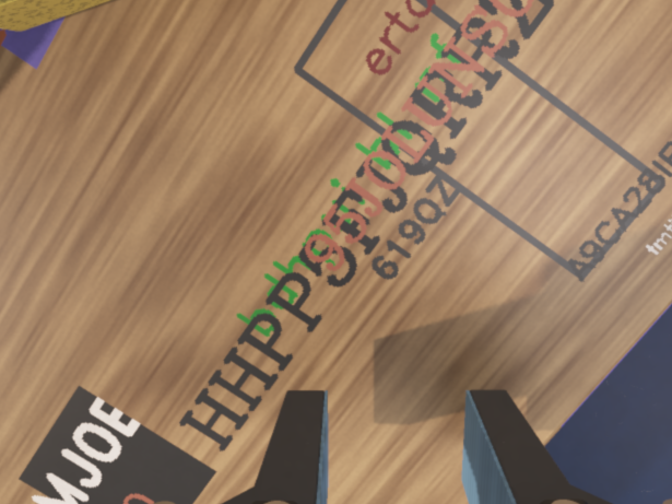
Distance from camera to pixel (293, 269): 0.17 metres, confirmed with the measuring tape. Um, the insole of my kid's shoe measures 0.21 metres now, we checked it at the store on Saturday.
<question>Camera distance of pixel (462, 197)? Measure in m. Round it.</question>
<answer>0.16 metres.</answer>
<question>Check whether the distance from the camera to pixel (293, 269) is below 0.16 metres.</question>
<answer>No.</answer>
